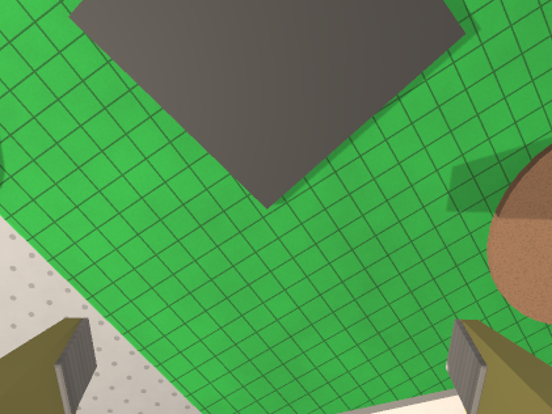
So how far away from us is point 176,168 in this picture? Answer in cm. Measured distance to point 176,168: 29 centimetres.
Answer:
29 centimetres
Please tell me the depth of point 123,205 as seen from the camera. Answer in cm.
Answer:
29.6 centimetres
